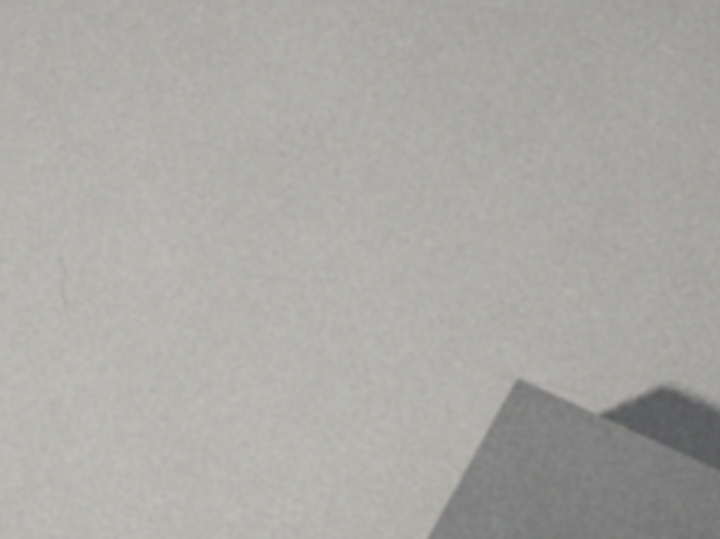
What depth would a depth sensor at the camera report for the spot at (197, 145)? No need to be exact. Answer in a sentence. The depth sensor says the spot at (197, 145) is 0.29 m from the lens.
The z-distance from the camera to the spot at (197, 145) is 0.29 m.

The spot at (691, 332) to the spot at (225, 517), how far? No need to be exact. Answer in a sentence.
The distance from the spot at (691, 332) to the spot at (225, 517) is 0.11 m.

